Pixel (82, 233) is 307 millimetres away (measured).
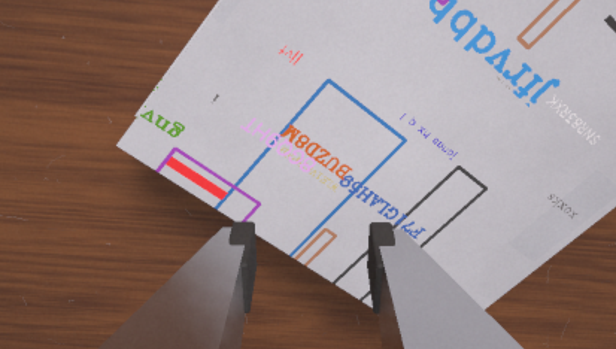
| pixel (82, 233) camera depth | 307 millimetres |
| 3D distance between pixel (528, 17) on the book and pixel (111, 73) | 187 millimetres |
